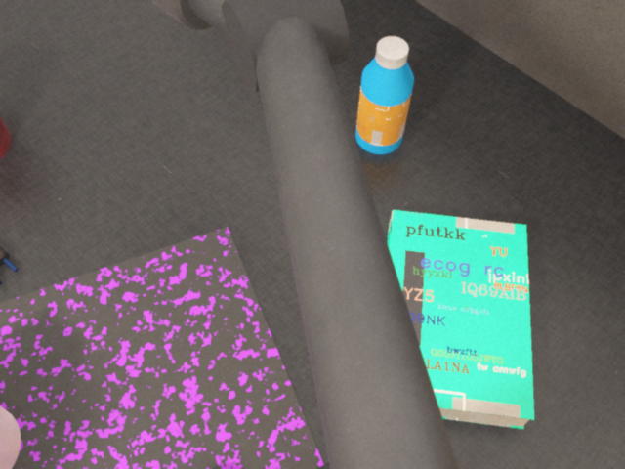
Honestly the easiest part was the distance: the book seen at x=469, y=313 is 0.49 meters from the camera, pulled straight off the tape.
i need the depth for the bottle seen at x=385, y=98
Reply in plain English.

That's 0.531 meters.

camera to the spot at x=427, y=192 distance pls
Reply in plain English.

It's 0.573 meters away.

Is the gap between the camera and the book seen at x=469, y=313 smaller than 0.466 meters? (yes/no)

No.

